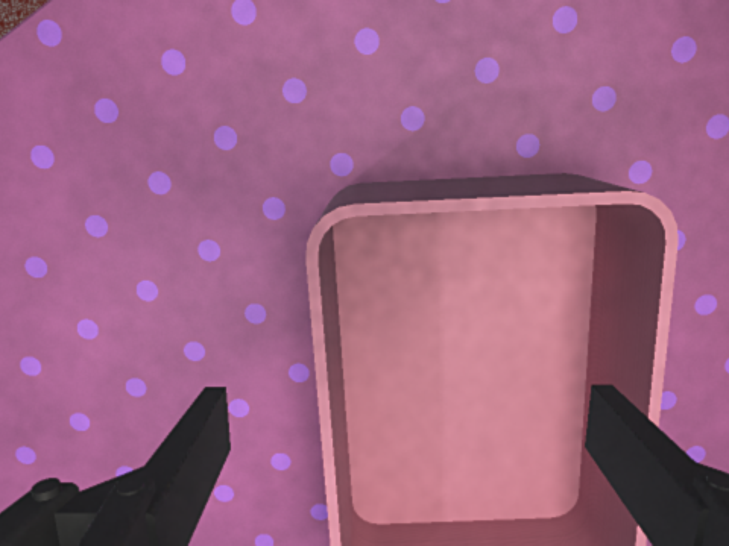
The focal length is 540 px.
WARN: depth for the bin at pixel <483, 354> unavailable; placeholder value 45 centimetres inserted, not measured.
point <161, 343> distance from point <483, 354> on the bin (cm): 19.5
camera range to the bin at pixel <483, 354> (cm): 32.3
